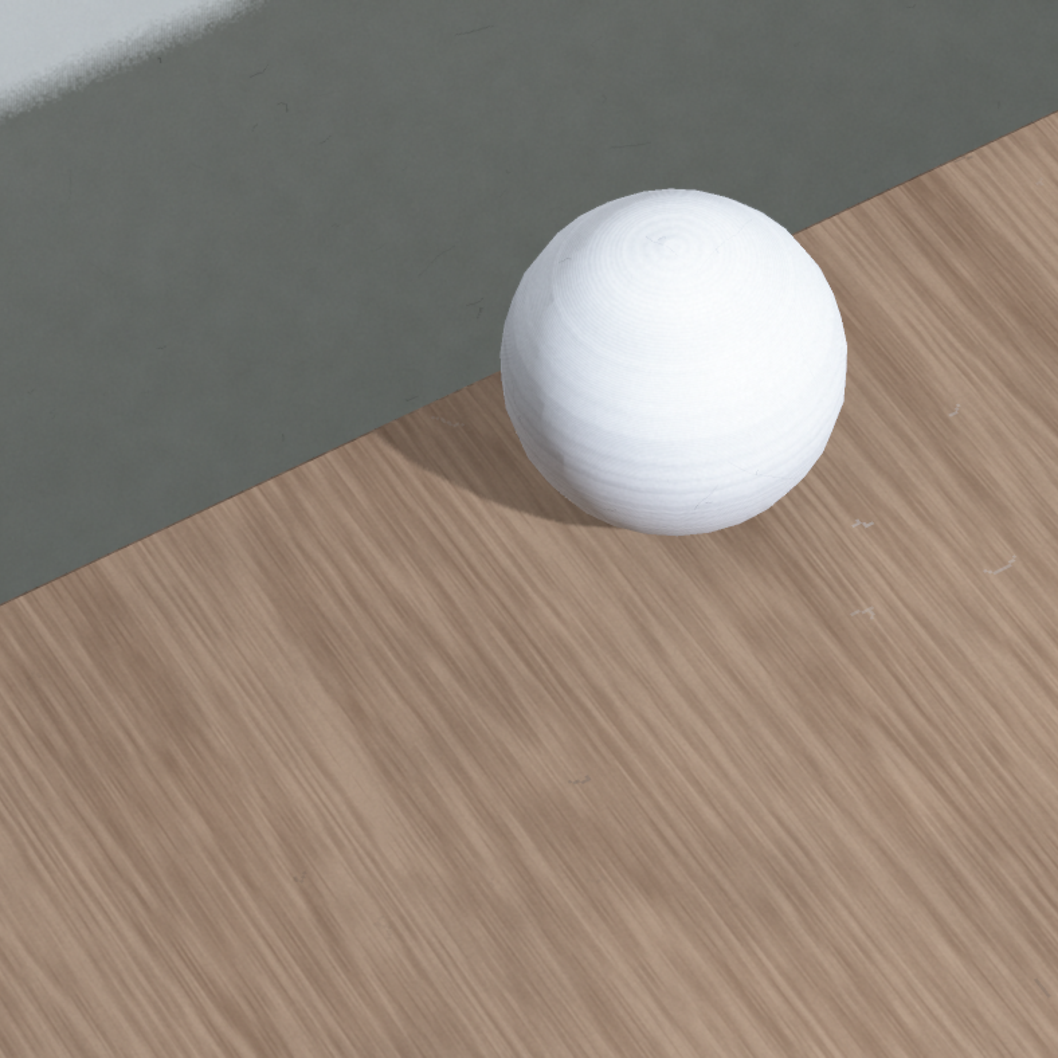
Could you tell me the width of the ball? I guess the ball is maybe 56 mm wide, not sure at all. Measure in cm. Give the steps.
Distance: about 96.0 cm
Endpoints: (501, 362), (845, 362)
Span in the image = 845 - 501 = 344 px
Focal length: about 5060 px
Real span = distance * span in the image / focal length = 96.0 * 344 / 5060 = 6.5 cm
